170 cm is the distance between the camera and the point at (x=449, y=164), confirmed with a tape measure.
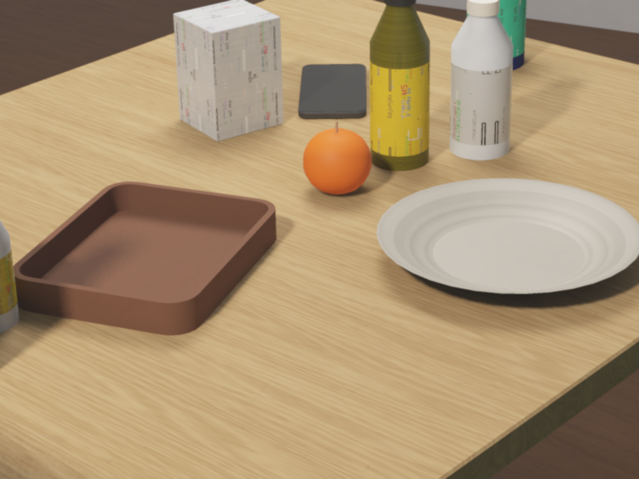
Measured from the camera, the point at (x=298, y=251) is 152.5 cm away.
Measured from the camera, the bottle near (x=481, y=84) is 167.2 cm away.
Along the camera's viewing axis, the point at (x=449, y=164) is 170 cm out.
